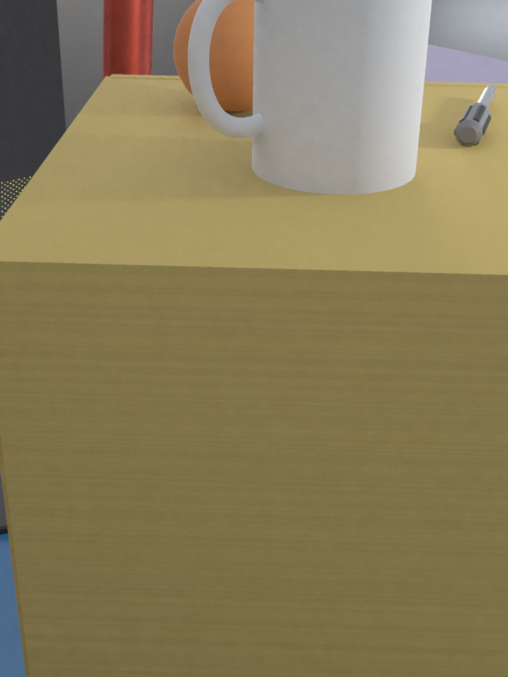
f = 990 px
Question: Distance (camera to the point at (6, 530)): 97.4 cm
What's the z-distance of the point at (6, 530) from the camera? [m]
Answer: 0.974 metres

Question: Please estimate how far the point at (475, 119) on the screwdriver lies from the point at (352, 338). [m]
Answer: about 0.232 metres

